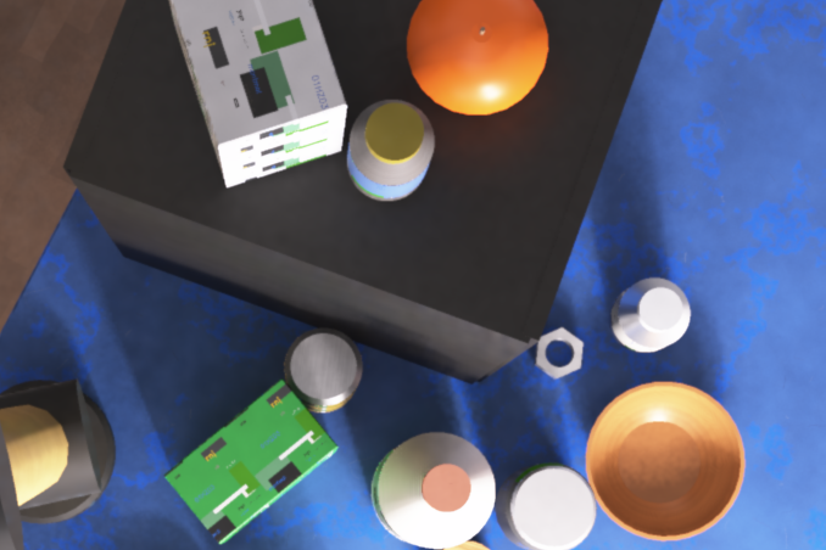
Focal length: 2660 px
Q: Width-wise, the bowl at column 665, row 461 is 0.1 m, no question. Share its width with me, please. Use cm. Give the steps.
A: True size = 10.0 cm (given)
No estimate is needed, so the answer is 10.0 cm.
